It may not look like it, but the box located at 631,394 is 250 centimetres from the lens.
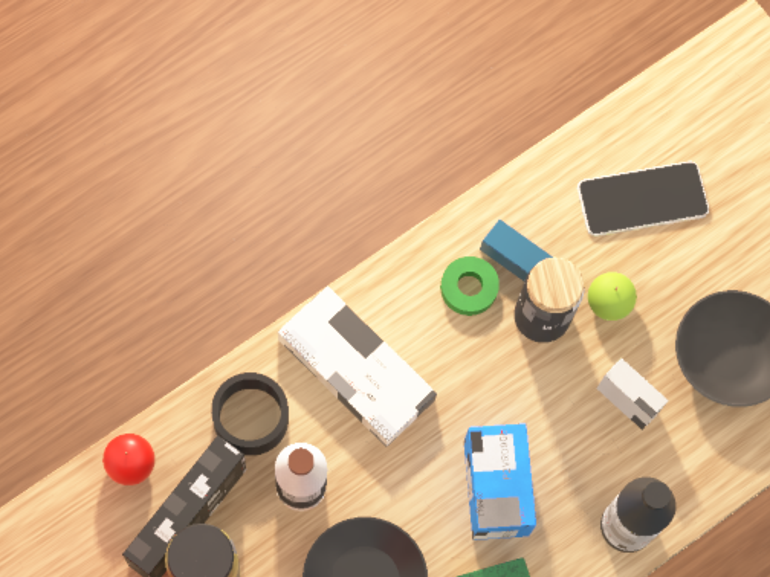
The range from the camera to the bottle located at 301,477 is 239 centimetres.
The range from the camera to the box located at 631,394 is 250 centimetres.
